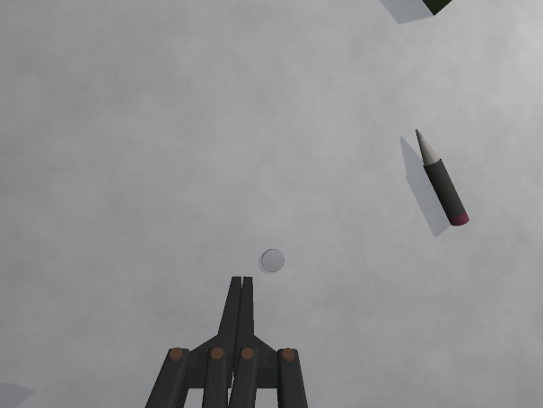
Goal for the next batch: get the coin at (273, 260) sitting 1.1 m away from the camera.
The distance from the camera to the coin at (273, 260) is 0.22 m.
